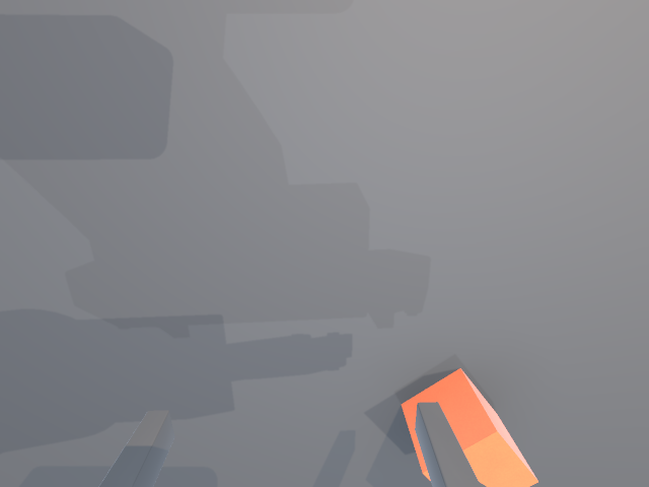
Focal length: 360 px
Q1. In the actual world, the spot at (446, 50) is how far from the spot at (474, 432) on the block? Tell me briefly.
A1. approx 0.144 meters

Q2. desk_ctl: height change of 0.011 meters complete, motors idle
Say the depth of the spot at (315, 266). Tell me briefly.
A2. About 0.151 meters.

